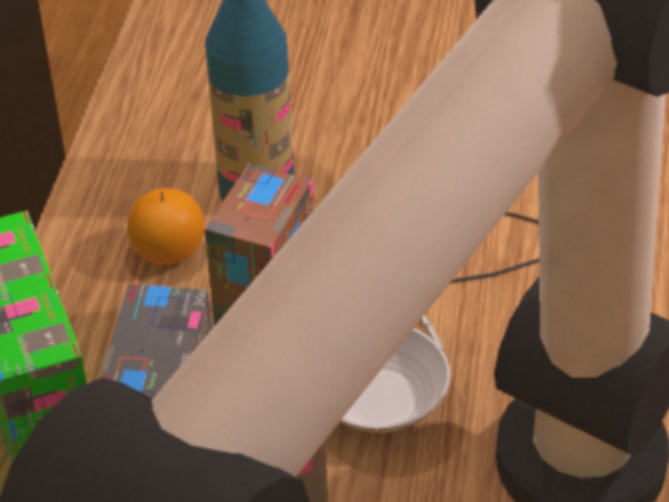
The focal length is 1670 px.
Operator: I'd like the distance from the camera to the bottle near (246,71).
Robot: Maybe 1517 millimeters.
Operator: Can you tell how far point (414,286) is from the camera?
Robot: The depth is 899 millimeters.
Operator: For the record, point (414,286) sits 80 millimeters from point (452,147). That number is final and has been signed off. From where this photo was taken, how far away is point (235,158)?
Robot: That's 1585 millimeters.
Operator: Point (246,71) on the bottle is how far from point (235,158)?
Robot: It comes to 108 millimeters.
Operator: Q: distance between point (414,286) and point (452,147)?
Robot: You said it's 80 millimeters.
